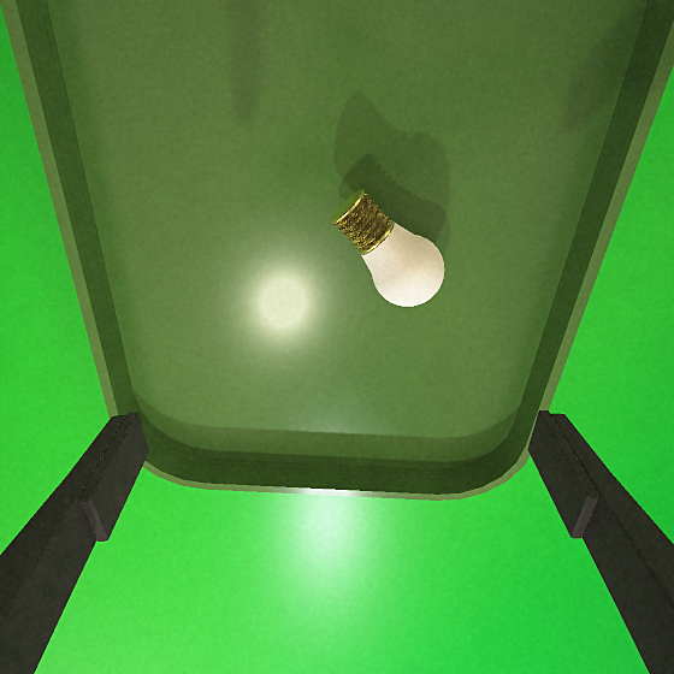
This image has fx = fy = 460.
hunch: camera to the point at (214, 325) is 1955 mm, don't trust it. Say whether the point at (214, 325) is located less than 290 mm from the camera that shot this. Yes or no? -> yes
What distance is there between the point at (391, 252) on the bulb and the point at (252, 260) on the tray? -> 62 mm
